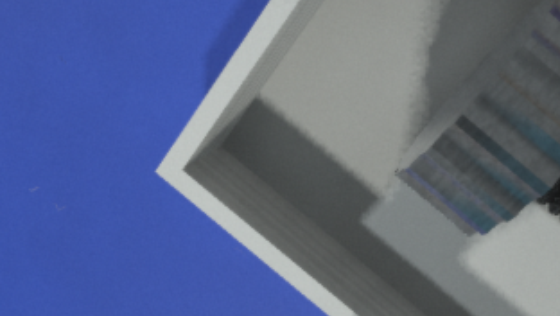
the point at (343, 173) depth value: 12.9 cm
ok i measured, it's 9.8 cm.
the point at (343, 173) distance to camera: 9.8 cm
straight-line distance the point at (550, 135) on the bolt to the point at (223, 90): 4.3 cm
